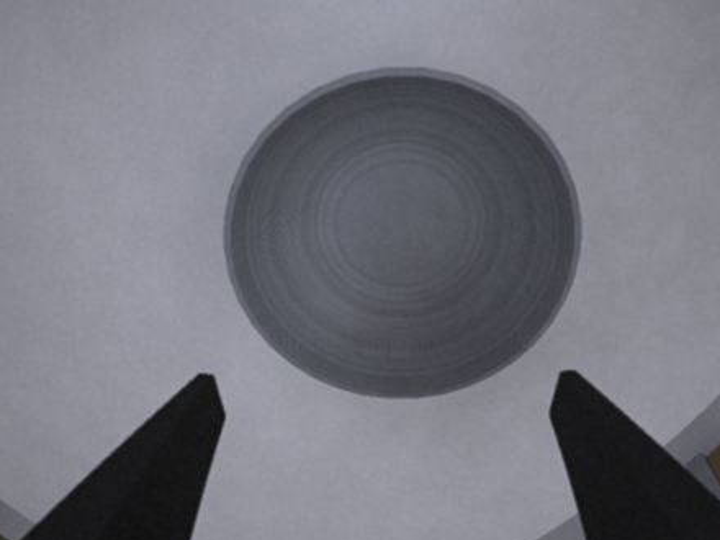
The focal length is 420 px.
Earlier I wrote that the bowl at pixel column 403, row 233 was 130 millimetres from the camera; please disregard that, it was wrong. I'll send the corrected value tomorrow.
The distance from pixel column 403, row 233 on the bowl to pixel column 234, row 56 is 112 millimetres.
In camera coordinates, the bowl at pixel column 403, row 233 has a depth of 195 millimetres.
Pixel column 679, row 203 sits 179 millimetres from the camera.
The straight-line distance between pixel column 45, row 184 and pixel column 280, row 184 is 154 millimetres.
